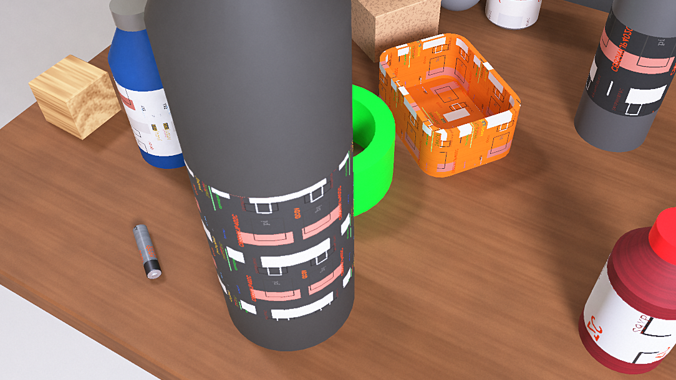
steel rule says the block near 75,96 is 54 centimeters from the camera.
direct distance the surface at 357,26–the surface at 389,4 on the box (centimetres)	4.3
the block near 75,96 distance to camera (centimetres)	54
